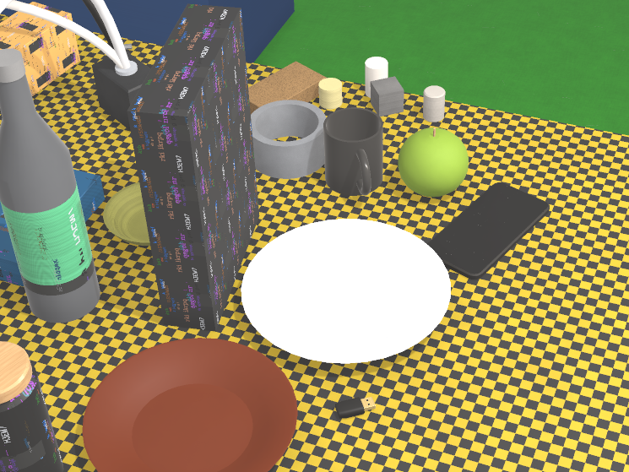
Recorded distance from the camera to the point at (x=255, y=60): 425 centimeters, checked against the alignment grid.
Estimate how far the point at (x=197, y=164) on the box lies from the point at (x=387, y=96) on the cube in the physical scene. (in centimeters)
62.7 centimeters

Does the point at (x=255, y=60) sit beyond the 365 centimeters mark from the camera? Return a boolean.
true

